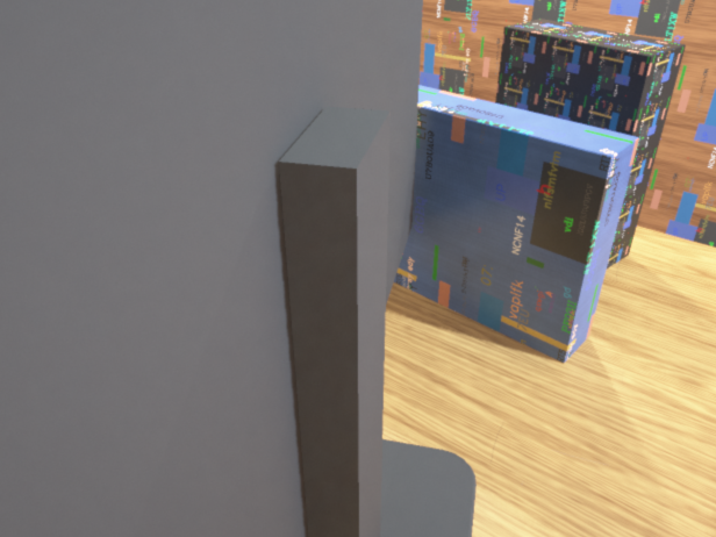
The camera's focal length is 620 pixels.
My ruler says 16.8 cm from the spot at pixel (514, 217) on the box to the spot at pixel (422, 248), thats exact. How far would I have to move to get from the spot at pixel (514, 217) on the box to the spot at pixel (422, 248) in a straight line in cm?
16.8 cm
